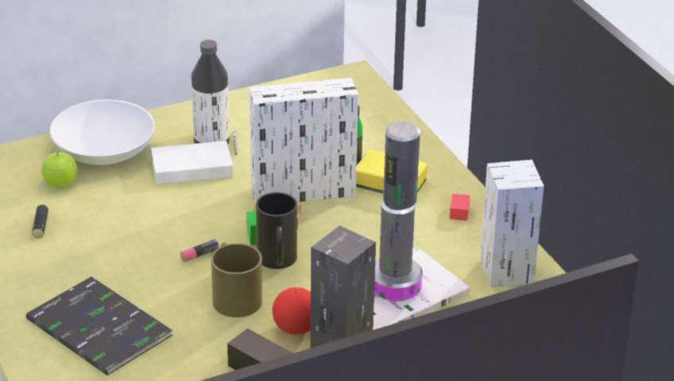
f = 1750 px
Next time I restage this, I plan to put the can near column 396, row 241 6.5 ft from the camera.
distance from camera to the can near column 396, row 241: 9 ft
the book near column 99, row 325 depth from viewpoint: 9 ft
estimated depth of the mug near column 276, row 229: 9.2 ft
